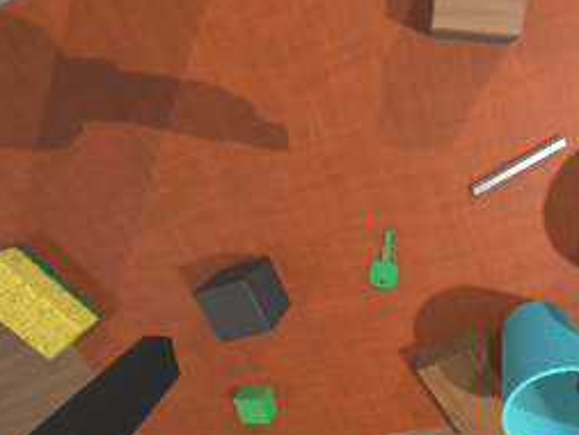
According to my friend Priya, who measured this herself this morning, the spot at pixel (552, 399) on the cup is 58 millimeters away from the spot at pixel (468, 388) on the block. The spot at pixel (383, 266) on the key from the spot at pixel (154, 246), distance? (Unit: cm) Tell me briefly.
Straight line: 17.5 centimeters.
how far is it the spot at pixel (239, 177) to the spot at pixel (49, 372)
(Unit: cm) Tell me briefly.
29 centimeters
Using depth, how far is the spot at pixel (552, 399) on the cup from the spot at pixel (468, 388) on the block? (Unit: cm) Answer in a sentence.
I get 5.8 centimeters.
